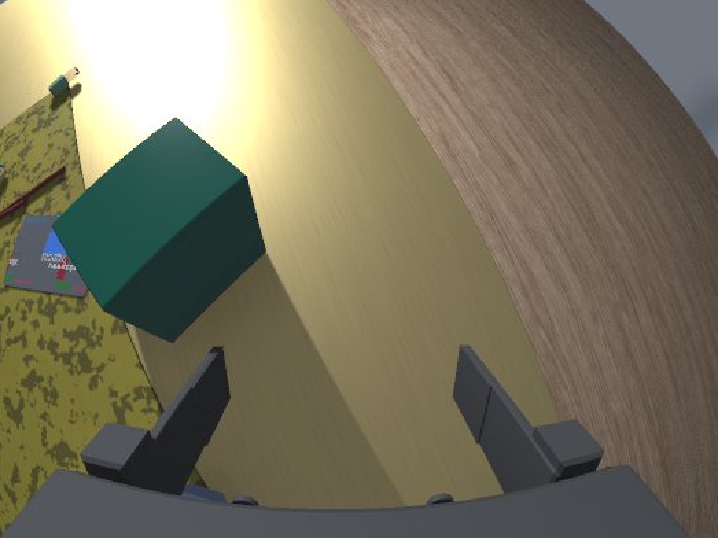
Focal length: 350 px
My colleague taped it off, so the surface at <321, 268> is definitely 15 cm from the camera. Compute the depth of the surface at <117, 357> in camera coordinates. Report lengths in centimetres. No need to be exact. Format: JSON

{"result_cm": 12}

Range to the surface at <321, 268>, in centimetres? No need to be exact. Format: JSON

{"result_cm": 15}

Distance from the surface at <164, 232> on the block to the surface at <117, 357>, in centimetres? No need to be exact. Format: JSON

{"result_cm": 8}

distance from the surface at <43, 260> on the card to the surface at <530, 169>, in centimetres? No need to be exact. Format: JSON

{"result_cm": 131}

